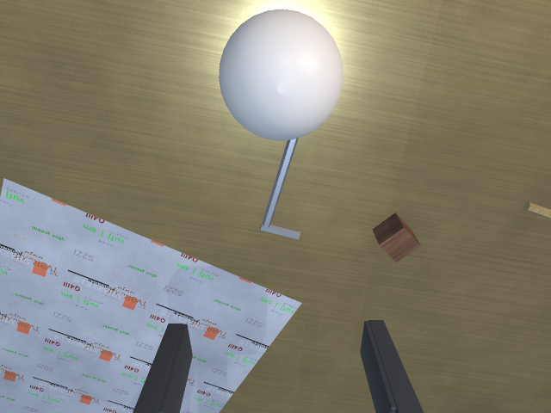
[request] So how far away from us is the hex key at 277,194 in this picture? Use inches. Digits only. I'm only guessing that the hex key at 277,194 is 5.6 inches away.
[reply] 8.6
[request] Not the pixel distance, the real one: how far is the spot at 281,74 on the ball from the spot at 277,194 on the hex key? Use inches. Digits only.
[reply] 3.6
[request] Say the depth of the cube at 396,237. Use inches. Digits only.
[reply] 8.5
